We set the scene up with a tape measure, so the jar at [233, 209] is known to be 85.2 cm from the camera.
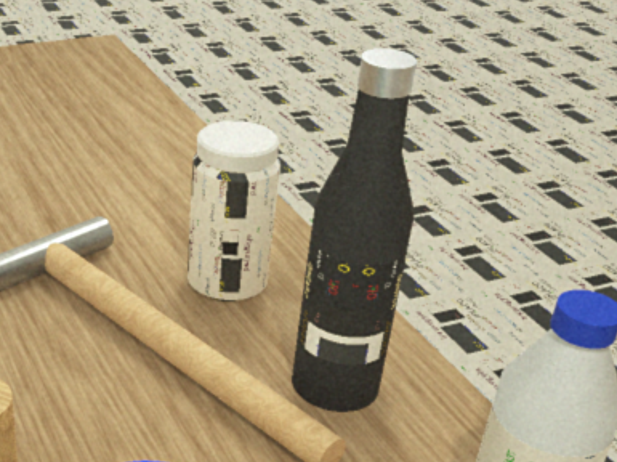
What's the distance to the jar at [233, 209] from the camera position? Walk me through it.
Depth ≈ 85.2 cm (given)
No estimate is needed, so the answer is 85.2 cm.
